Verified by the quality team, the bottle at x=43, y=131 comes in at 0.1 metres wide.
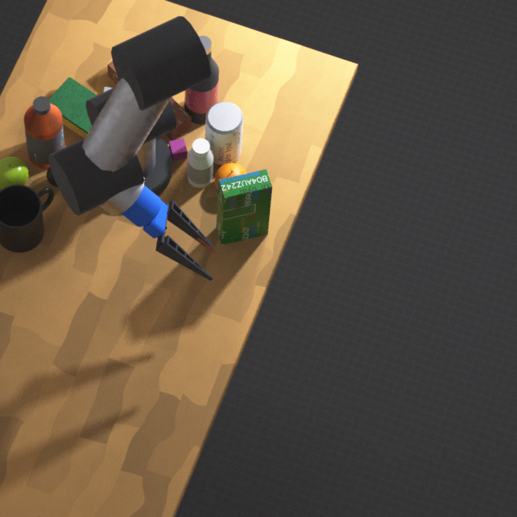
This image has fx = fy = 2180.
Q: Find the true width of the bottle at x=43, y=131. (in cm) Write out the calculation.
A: Physical size = 10.0 cm (as stated)
There's nothing to calculate: the width is 10.0 cm.
